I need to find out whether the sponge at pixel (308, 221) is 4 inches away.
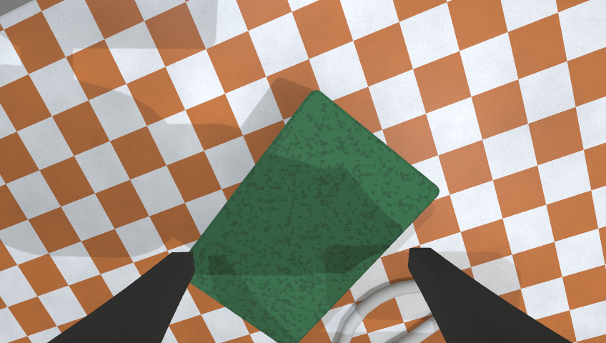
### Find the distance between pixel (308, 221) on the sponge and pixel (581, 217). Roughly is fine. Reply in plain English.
Approximately 5 inches.

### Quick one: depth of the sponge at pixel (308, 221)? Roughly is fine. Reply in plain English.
Depth: 5 inches.

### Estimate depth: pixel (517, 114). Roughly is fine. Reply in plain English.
About 5 inches.

